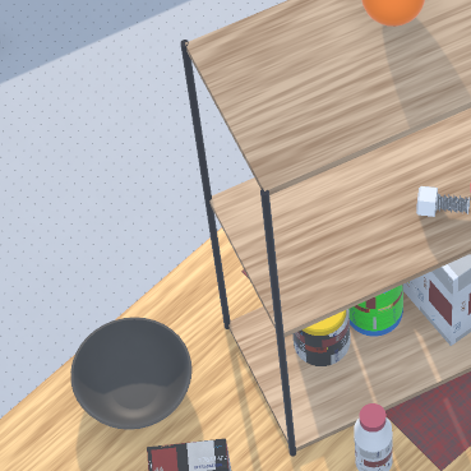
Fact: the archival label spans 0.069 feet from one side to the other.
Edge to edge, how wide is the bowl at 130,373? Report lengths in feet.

0.4 feet

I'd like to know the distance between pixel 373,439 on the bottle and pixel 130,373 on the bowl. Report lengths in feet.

1.1 feet

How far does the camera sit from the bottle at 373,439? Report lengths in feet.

8.9 feet

